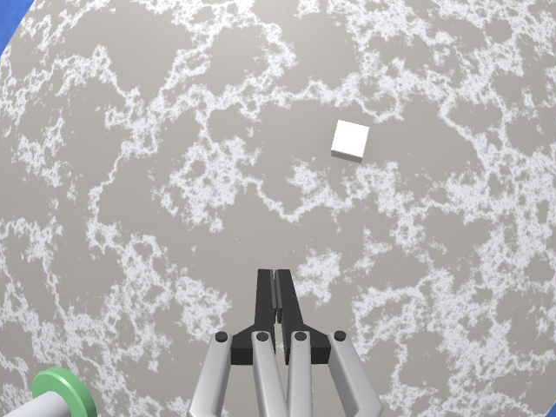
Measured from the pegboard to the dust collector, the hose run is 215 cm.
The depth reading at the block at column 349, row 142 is 25.8 cm.
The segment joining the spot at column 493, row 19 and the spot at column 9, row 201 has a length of 56.3 cm.
